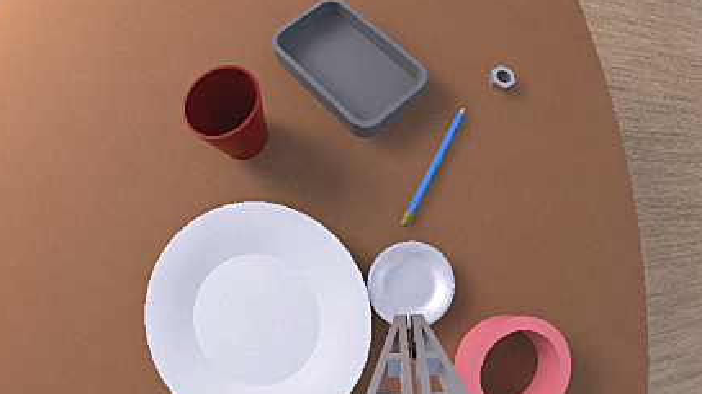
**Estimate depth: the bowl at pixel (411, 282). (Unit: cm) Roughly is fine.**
Approx. 36 cm.

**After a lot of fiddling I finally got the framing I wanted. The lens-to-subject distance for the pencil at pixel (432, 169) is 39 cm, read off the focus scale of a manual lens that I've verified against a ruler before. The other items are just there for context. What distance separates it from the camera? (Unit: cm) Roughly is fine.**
39 cm.

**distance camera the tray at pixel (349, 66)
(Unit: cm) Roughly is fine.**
Approx. 43 cm.

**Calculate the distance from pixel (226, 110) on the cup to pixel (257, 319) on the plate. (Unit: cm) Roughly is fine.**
Approx. 21 cm.

